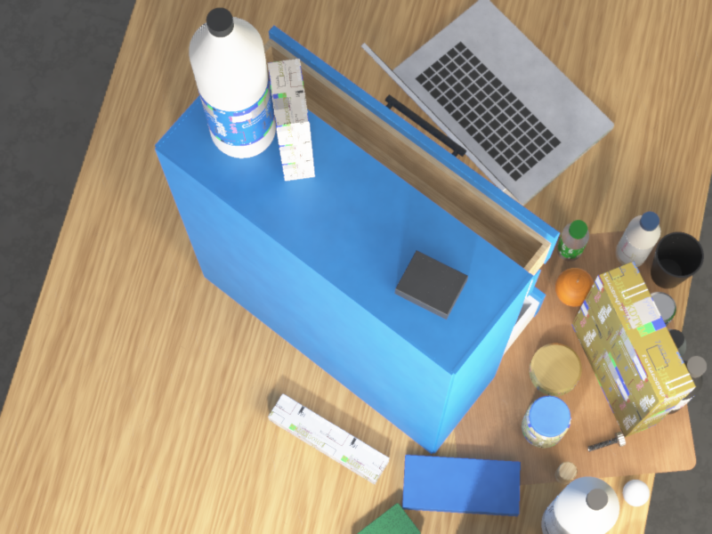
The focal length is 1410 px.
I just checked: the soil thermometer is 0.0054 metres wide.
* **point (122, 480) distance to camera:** 2.34 metres.
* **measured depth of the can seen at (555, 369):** 2.35 metres.
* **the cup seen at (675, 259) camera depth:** 2.43 metres.
